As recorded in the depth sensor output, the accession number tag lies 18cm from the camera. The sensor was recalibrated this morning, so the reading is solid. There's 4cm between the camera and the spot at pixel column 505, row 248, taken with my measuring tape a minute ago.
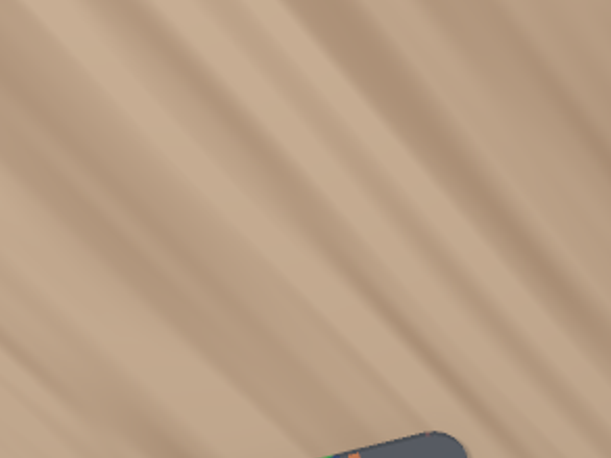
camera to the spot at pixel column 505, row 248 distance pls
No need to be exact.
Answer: 4cm.
